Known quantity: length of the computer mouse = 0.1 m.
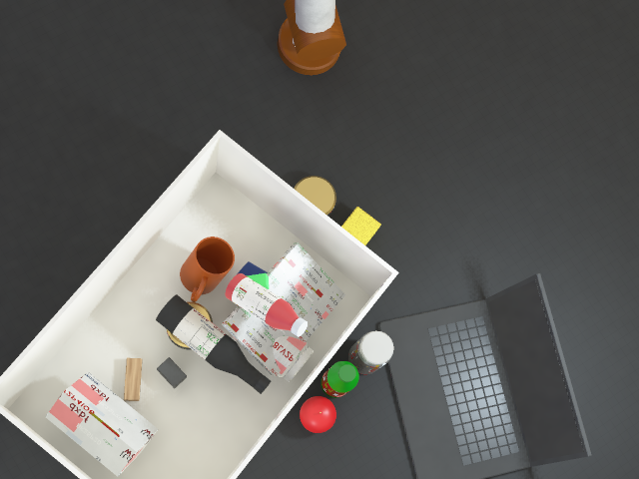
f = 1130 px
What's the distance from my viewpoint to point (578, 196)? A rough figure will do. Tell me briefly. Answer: 2.3 m.
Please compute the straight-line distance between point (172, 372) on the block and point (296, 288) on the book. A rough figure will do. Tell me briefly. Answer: About 0.3 m, straight-line.
